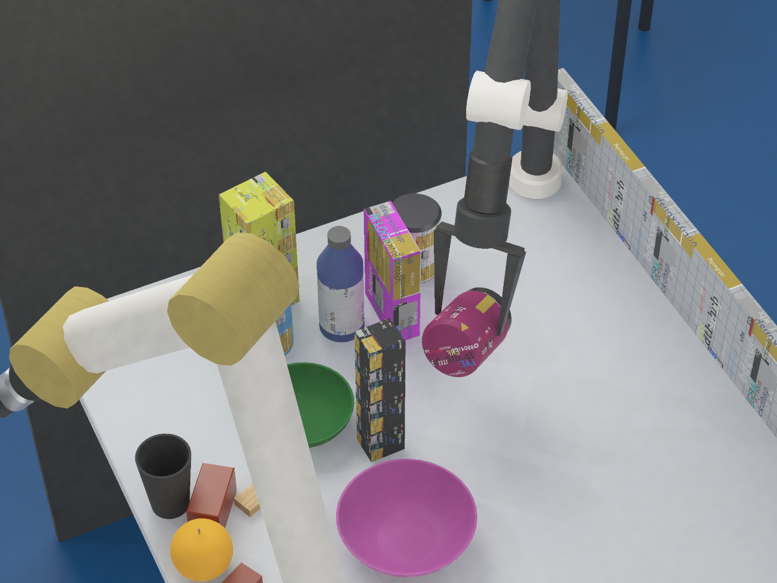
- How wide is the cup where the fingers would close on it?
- 0.06 m
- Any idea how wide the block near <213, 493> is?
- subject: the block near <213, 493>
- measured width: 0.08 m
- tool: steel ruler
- 0.08 m
